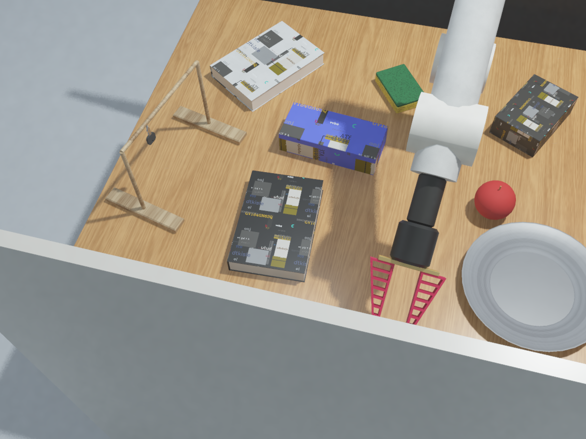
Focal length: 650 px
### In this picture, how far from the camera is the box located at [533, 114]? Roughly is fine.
127 cm

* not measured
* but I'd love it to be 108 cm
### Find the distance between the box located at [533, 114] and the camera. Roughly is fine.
127 cm

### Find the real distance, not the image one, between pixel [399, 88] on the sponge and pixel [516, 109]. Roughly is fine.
24 cm

